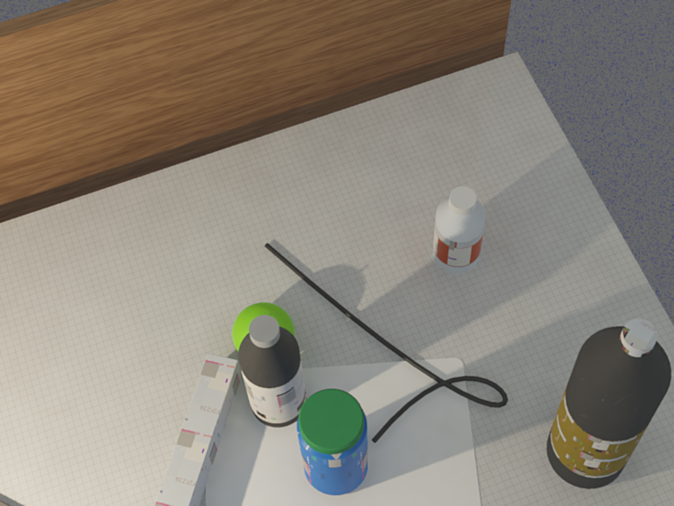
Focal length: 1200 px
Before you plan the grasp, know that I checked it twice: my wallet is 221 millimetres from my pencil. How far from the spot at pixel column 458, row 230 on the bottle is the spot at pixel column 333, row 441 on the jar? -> About 305 millimetres
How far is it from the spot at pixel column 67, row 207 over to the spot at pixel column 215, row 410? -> About 358 millimetres
